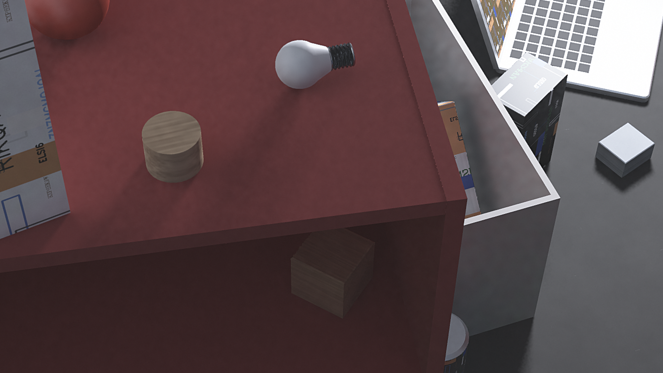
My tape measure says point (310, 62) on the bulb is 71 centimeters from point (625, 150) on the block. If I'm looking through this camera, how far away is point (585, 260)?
around 126.2 centimeters
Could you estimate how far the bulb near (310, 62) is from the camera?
around 68 centimeters
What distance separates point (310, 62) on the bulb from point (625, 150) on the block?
71 centimeters
